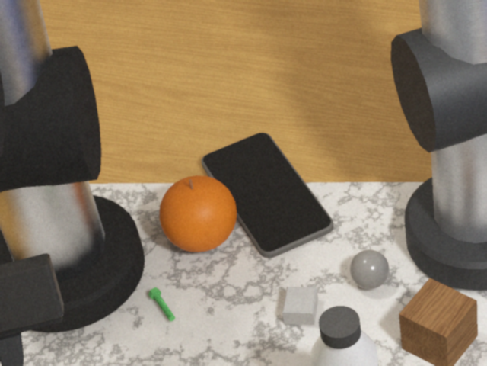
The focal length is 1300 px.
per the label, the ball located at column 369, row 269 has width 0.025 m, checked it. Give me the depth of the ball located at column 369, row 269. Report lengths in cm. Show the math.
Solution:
Real span: about 2.5 cm (given)
Endpoints: (349, 269), (389, 269)
Apparent span = 389 - 349 = 40 px
Distance from the camera = focal length * real span / apparent span = 1300 * 2.5 / 40 = 81.2 cm
